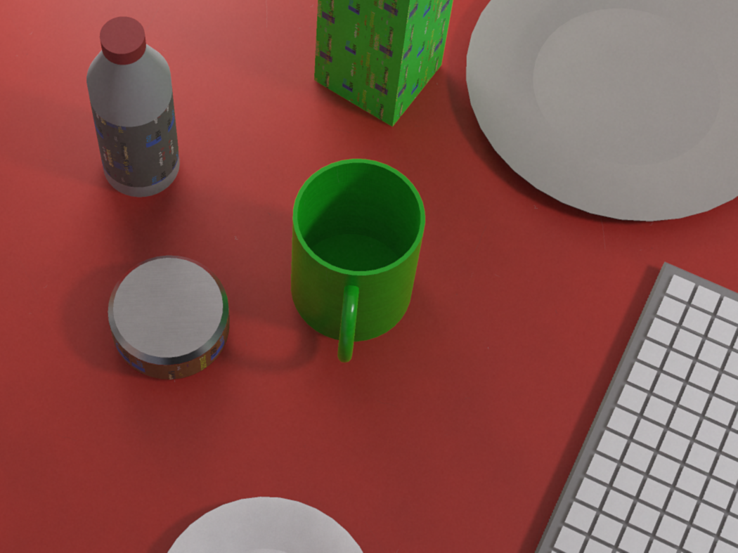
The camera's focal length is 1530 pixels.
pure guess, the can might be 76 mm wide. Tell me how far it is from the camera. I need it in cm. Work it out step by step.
Real size ≈ 8.3 cm
Opposite edges: (110, 325), (228, 310)
Size in pixels = √((228 − 110)² + (325 − 310)²) = 119 px
Depth = focal length × real size / size in pixels = 1530 × 8.3 / 119 = 106.7 cm
